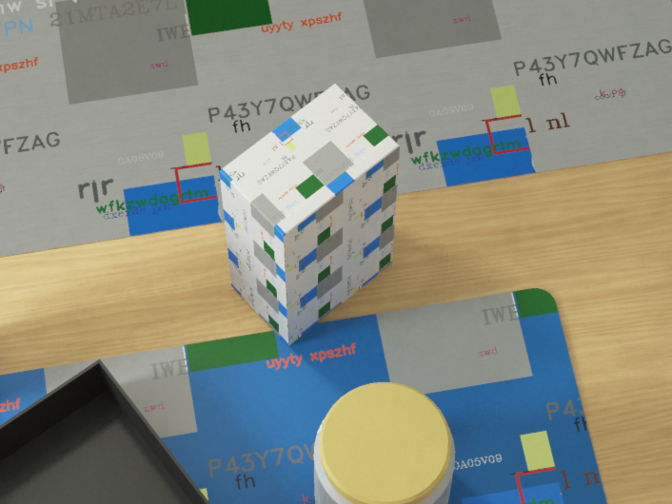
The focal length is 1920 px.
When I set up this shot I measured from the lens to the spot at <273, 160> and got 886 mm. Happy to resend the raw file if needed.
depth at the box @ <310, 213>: 874 mm
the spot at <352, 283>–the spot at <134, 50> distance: 822 mm
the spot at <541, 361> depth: 978 mm
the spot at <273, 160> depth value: 886 mm
